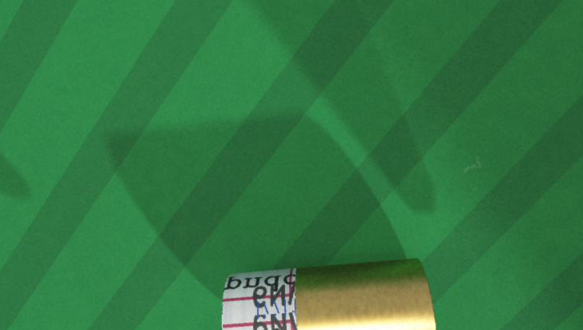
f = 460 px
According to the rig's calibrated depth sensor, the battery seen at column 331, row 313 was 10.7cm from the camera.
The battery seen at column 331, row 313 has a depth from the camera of 10.7cm.
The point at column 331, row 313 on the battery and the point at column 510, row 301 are 5.7cm apart.
